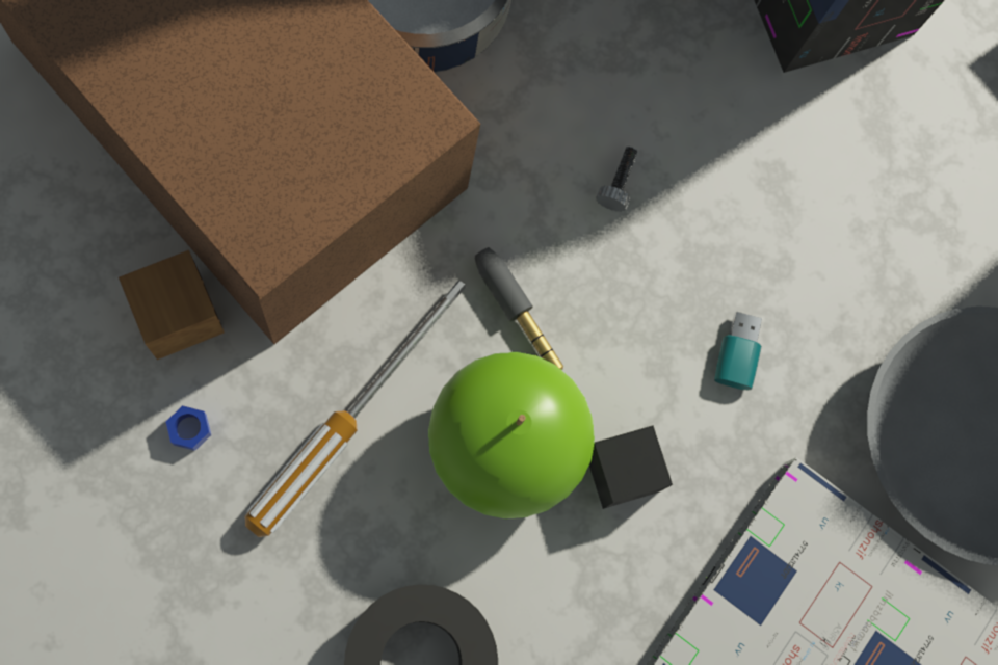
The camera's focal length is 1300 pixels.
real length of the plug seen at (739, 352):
0.034 m
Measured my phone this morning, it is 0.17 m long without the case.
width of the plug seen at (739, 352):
0.017 m
